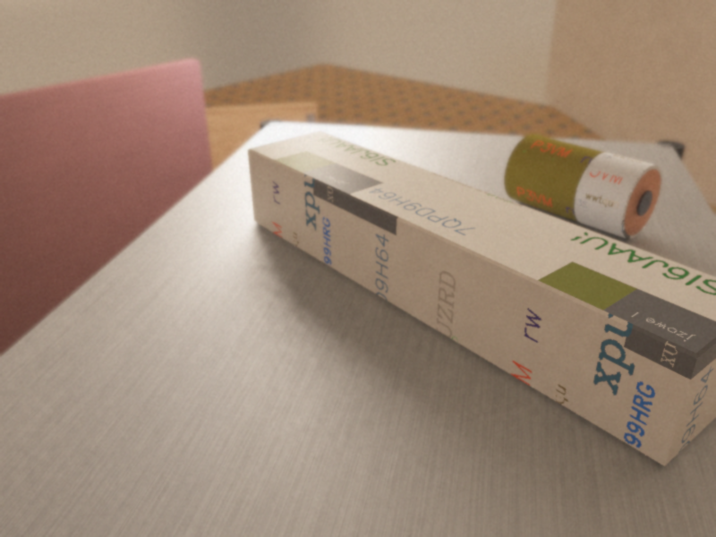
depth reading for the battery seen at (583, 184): 28 cm
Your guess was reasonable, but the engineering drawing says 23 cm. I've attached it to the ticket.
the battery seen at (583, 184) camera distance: 23 cm
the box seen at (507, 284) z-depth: 15.7 cm
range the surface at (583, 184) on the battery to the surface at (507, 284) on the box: 9.1 cm
